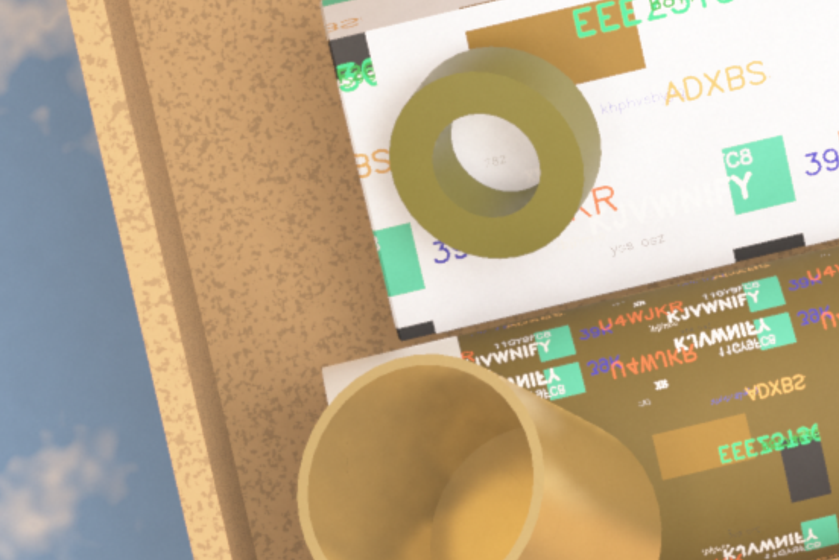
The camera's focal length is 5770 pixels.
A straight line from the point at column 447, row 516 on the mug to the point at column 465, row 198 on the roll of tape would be 0.1 m long.
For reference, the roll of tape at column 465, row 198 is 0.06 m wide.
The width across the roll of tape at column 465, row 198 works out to 0.06 m.
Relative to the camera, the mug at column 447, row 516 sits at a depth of 1.72 m.
